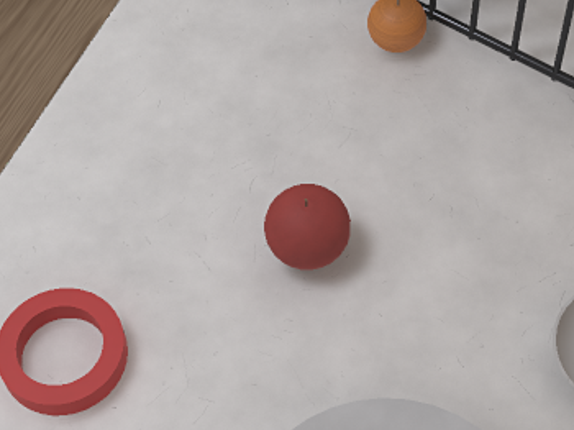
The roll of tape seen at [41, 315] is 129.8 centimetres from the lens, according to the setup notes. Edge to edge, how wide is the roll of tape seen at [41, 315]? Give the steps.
Distance from the camera = 129.8 cm (your figure)
Edge pixels: (3, 380), (121, 322)
Apparent size = √((121 - 3)² + (380 - 322)²) = 131 px
Focal length ≈ 1290 px
Physical size = distance from the camera · apparent size / focal length = 129.8 · 131 / 1290 = 13.2 cm
